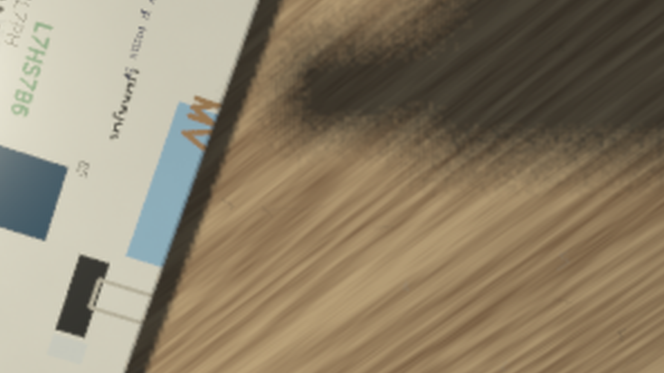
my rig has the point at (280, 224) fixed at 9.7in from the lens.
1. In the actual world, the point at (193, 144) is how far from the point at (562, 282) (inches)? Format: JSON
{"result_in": 4.5}
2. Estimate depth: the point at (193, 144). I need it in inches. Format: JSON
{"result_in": 8.5}
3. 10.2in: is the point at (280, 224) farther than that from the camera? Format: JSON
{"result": false}
